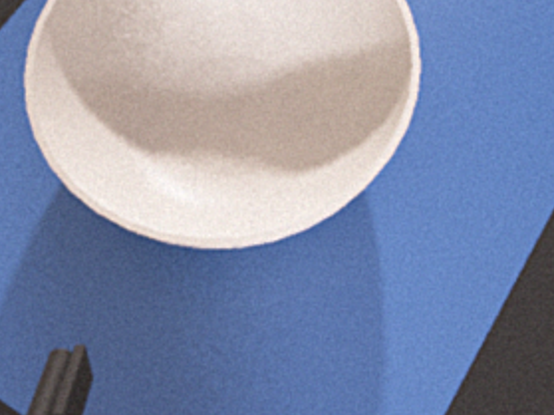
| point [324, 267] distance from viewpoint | 30.5 cm |
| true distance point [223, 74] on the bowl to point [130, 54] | 4.5 cm |
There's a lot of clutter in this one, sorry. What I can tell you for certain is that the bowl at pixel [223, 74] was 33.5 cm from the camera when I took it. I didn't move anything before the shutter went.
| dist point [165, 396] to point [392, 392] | 9.4 cm |
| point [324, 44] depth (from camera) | 32.9 cm |
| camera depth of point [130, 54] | 33 cm |
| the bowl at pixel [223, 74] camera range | 33.5 cm |
